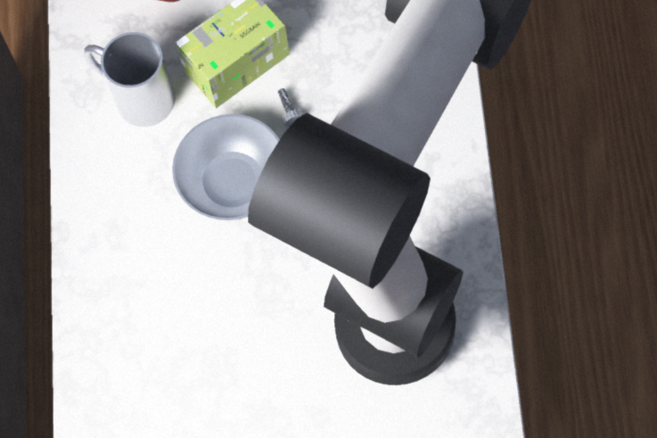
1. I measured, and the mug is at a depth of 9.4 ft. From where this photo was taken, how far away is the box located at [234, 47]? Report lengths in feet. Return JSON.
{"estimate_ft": 9.2}
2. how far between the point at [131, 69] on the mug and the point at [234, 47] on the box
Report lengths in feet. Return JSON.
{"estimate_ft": 0.6}
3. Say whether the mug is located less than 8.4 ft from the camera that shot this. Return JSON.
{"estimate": false}
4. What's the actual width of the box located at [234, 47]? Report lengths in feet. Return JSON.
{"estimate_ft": 0.6}
